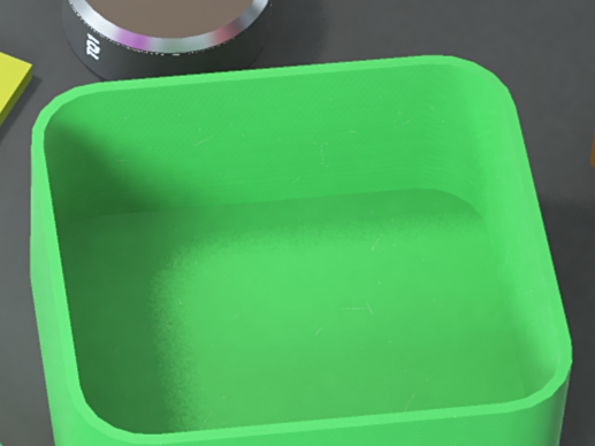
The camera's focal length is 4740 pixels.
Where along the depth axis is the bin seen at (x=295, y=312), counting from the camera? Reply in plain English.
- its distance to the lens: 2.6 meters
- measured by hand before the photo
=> 2.6 meters, as you mentioned.
